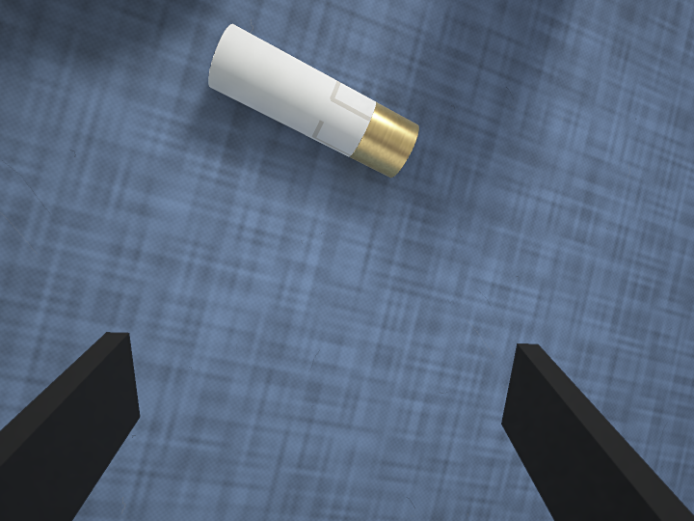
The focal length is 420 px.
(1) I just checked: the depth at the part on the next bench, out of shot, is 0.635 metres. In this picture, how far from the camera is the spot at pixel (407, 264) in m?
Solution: 0.167
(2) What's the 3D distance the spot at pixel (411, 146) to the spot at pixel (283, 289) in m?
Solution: 0.068
